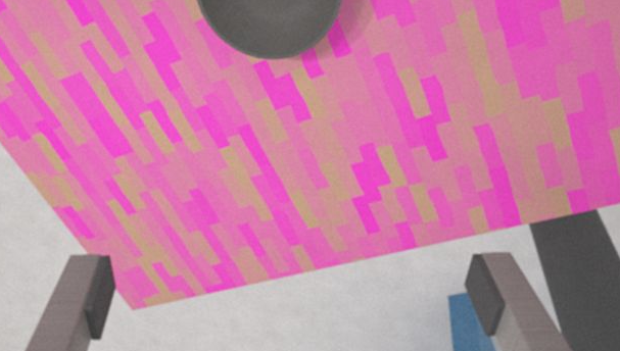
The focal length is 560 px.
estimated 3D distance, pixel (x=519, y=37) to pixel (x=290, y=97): 6.9 inches
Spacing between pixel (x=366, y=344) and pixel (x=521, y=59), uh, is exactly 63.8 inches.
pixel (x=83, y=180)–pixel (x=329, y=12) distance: 12 inches
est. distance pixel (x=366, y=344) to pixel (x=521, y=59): 63.8 inches
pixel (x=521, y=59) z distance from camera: 16.3 inches
